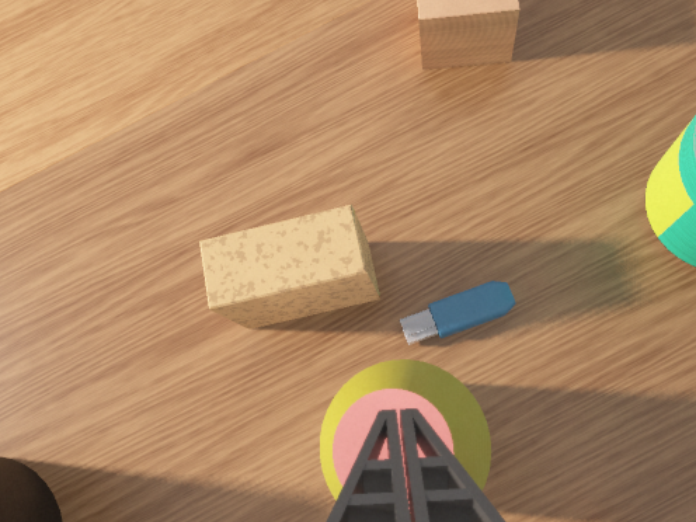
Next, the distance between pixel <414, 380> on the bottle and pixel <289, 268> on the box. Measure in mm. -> 92
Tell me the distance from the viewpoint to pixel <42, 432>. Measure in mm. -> 333
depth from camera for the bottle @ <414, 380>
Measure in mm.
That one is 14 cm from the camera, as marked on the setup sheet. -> 140
